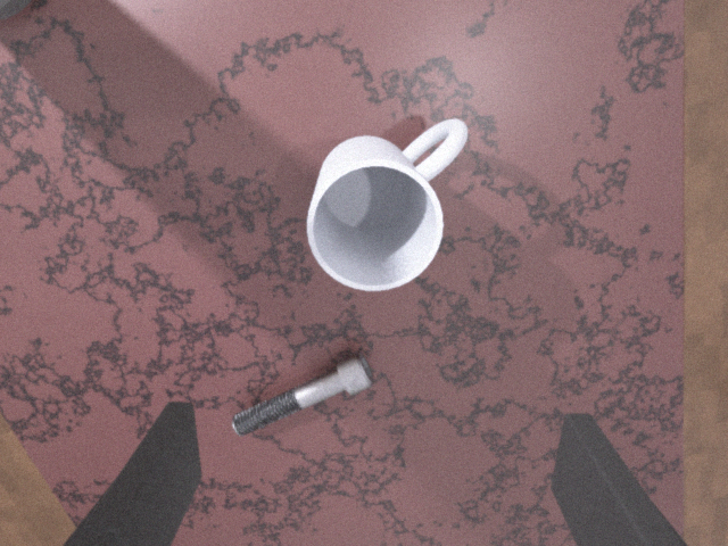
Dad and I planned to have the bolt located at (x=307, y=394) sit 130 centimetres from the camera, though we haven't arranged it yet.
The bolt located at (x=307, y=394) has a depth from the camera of 38.4 centimetres.
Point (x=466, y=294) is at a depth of 38.2 centimetres.
